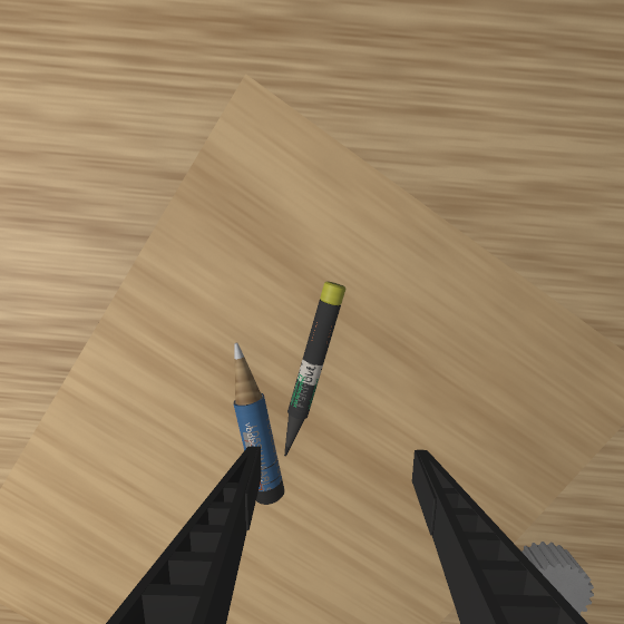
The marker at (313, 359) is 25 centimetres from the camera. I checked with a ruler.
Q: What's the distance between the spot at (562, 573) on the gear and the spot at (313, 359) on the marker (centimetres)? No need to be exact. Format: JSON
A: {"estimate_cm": 24}
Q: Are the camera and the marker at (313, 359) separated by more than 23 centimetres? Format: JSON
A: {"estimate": true}
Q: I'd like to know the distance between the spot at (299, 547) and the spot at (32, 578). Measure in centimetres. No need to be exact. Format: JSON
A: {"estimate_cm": 22}
